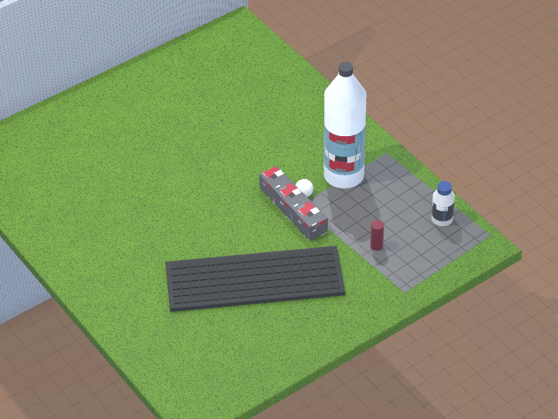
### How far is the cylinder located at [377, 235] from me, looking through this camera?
About 12.2 ft

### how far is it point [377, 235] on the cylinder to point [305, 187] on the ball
About 0.7 ft

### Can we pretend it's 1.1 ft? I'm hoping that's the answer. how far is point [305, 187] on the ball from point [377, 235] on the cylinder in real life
About 0.7 ft

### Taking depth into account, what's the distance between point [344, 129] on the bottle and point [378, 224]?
About 0.7 ft

